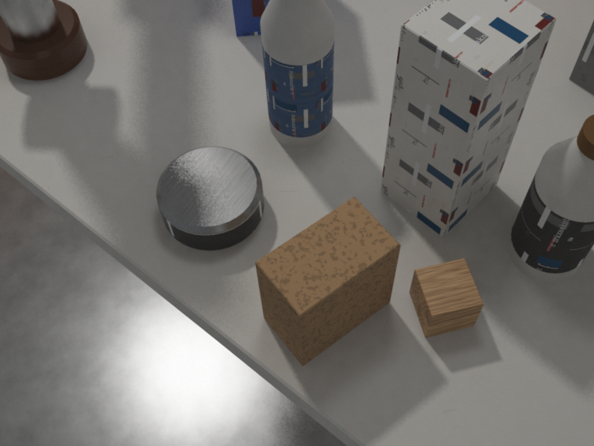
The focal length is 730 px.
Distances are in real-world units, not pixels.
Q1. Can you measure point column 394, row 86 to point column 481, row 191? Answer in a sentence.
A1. Between point column 394, row 86 and point column 481, row 191, the distance is 137 millimeters.

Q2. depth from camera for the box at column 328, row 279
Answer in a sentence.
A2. The box at column 328, row 279 is at a depth of 479 millimeters.

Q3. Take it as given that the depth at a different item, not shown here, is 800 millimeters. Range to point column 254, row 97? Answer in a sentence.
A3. The distance between the lens and point column 254, row 97 is 682 millimeters.

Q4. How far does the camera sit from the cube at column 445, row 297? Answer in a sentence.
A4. The cube at column 445, row 297 is at a depth of 526 millimeters.

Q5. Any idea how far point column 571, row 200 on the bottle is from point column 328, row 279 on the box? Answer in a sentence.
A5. A straight line from point column 571, row 200 on the bottle to point column 328, row 279 on the box would be 171 millimeters long.

